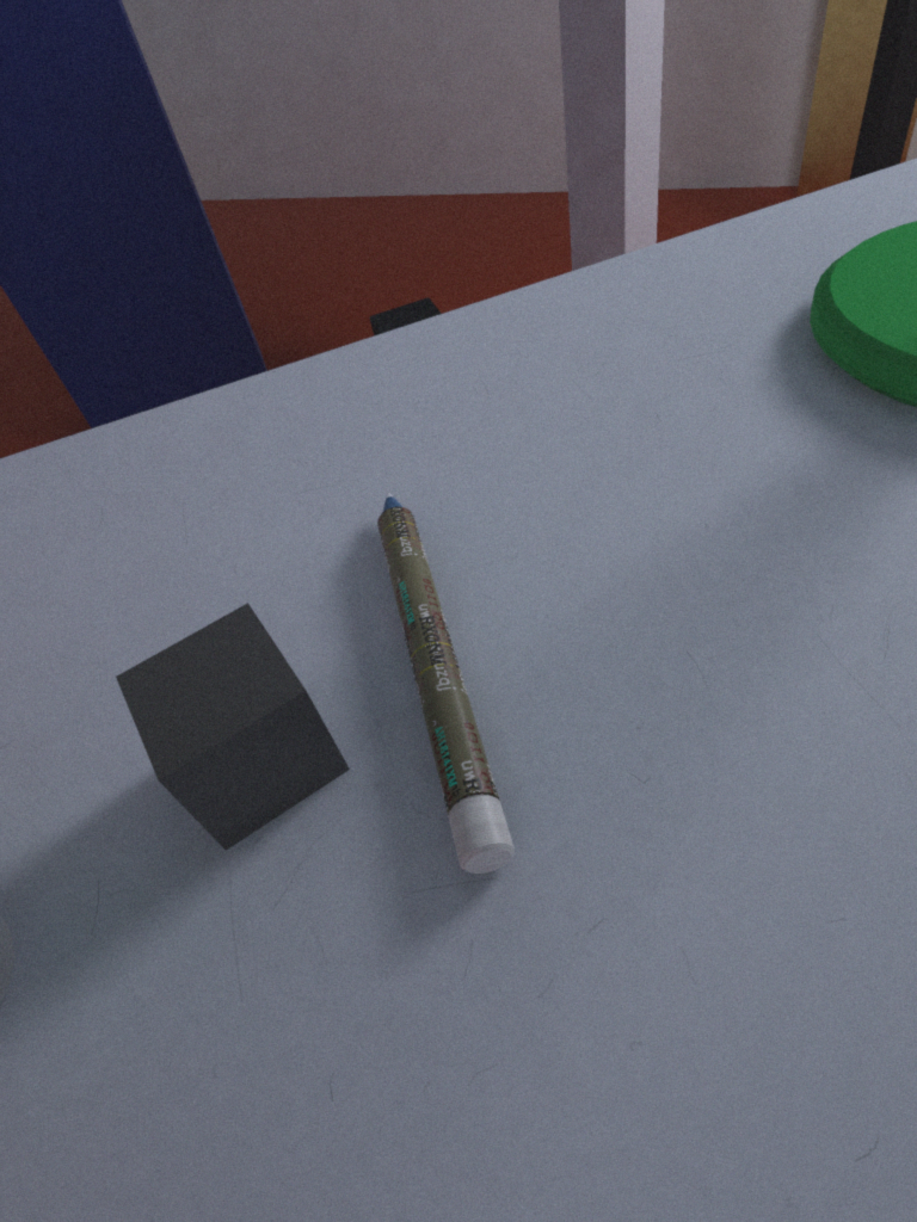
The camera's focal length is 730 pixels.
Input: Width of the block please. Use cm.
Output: 3.6
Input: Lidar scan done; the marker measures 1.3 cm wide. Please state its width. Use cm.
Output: 1.3
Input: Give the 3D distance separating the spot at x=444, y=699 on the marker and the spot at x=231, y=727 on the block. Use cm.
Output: 5.7
